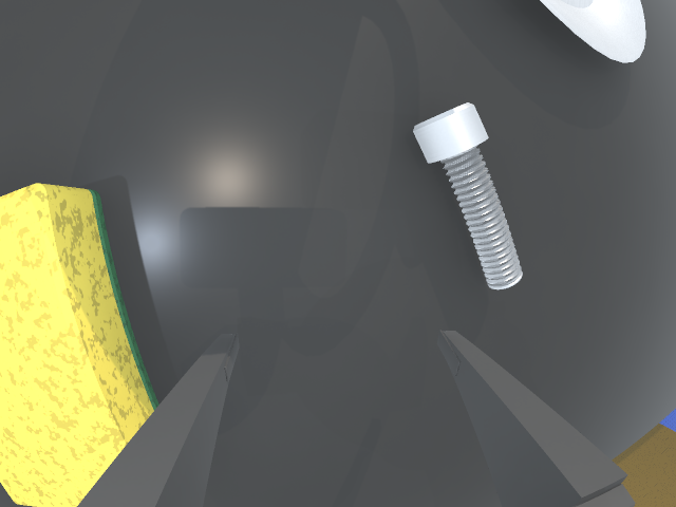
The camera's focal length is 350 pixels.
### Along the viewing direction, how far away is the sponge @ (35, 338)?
Its depth is about 6.4 centimetres.

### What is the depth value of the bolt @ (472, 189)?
11.5 centimetres from the camera.

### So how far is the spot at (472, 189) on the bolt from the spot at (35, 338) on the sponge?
The distance is about 14.3 centimetres.

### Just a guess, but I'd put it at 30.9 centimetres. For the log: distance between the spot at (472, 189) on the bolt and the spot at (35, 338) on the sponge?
That's roughly 14.3 centimetres.

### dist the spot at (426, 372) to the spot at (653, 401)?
Somewhere around 32.6 centimetres.

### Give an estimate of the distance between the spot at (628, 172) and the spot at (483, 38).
Around 13.9 centimetres.

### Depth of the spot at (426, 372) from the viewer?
It's about 14 centimetres away.

